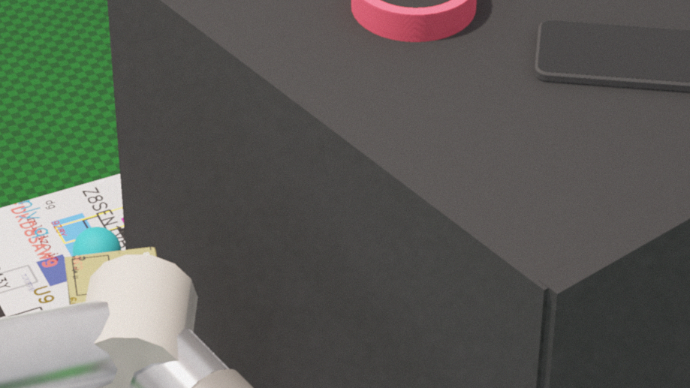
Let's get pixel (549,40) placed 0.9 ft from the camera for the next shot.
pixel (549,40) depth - 5.2 ft
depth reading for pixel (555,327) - 4.6 ft
